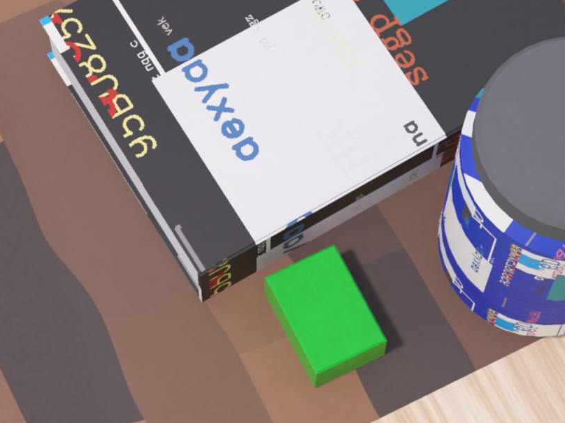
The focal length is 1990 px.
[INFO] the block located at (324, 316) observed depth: 75.4 centimeters
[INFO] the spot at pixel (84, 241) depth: 78.5 centimeters
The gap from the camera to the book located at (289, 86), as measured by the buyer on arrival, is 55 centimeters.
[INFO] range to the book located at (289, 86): 55 centimeters
